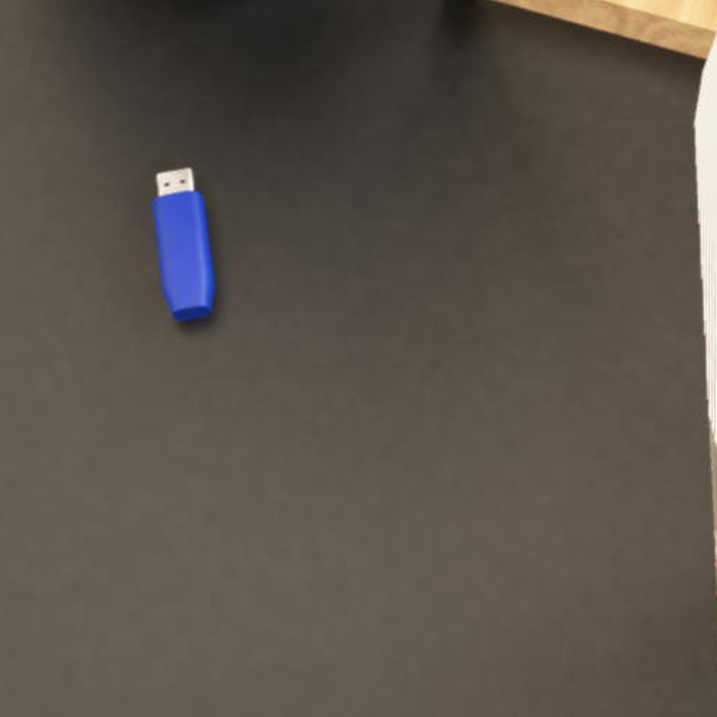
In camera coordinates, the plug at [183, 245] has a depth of 63.1 cm.
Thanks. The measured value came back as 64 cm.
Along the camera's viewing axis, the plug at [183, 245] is 64 cm out.
